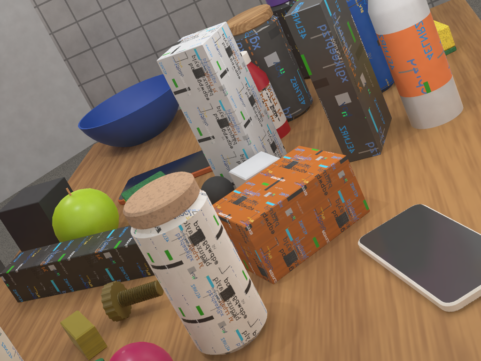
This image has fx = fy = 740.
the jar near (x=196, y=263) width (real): 2.5in
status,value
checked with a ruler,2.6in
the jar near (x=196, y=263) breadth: 2.6in
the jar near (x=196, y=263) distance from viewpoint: 22.7in
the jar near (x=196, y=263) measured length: 6.2in
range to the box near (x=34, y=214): 38.3in
